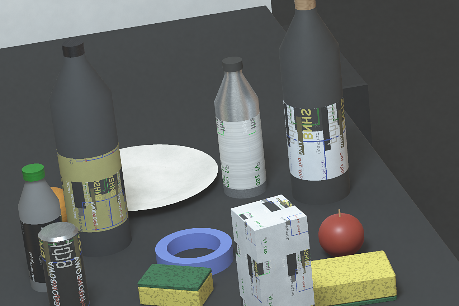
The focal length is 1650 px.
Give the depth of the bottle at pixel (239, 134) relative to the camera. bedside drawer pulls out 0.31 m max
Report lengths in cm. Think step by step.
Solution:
Actual span ≈ 21.7 cm
Endpoints: (231, 56), (246, 197)
Span in the image = √((246 - 231)² + (197 - 56)²) = 142 px
Depth = focal length · actual span / span in the image = 1650 · 21.7 / 142 = 252.1 cm
